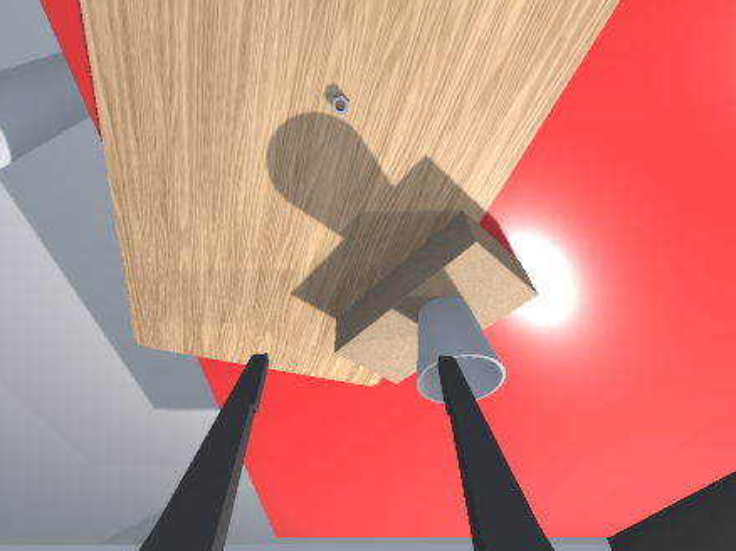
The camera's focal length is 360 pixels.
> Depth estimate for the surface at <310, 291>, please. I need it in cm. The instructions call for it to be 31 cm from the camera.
Seen from the camera, the surface at <310, 291> lies at a depth of 43.4 cm.
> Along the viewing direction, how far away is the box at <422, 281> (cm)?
In camera coordinates, the box at <422, 281> has a depth of 35.8 cm.
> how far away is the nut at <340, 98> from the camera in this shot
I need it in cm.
In camera coordinates, the nut at <340, 98> has a depth of 29.3 cm.
